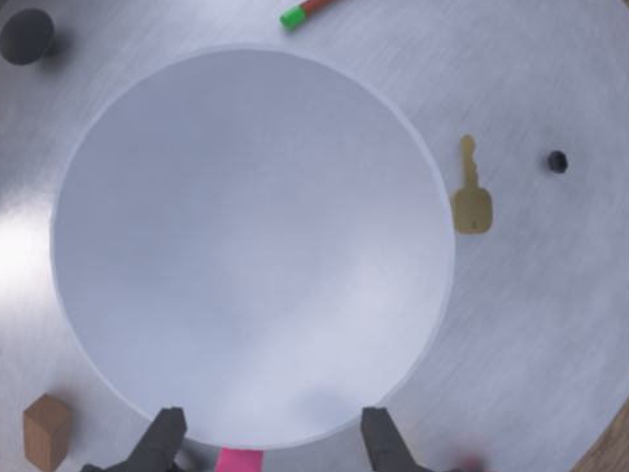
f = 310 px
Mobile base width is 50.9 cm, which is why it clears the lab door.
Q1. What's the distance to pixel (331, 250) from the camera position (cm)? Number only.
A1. 14.9

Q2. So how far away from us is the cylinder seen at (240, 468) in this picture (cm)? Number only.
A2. 11

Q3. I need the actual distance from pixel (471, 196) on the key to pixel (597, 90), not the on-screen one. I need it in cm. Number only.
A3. 16.5

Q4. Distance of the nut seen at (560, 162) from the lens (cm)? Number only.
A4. 15.3

